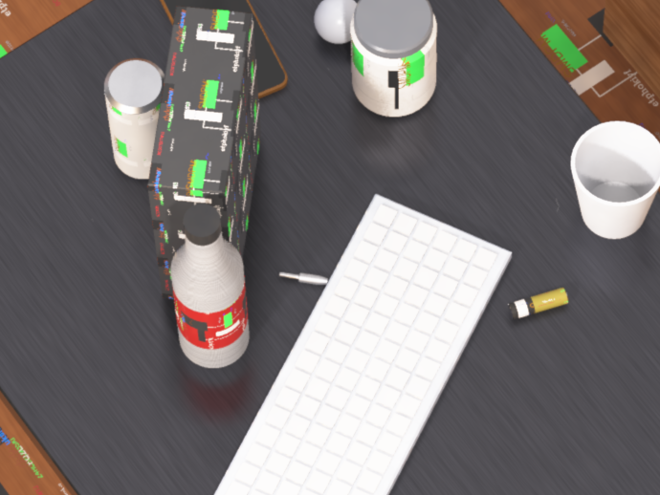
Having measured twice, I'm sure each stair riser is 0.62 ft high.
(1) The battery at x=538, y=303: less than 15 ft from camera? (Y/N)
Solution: Y
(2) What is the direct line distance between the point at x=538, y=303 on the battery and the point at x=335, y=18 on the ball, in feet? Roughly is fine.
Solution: 1 ft
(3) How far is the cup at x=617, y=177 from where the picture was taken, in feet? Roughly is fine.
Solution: 12 ft
